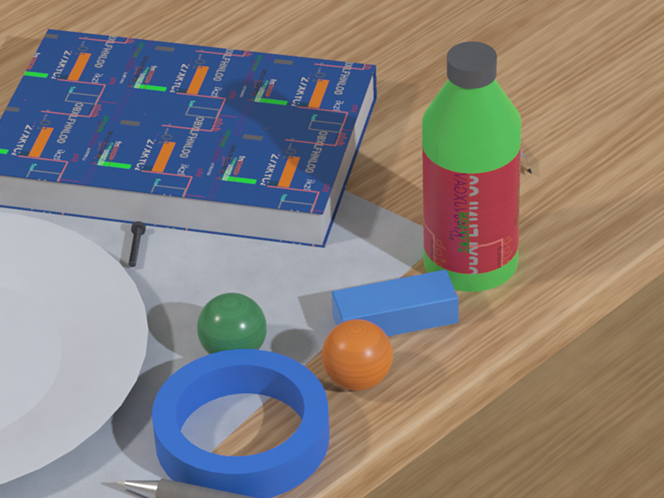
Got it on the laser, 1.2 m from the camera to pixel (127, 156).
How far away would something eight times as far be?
9.6 m
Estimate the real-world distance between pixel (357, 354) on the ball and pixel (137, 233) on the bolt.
around 0.16 m
